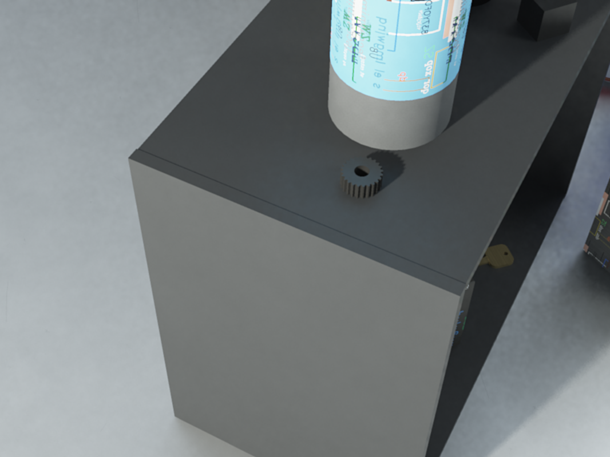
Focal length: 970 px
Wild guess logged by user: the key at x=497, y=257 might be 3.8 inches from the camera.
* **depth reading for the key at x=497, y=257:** 35.6 inches
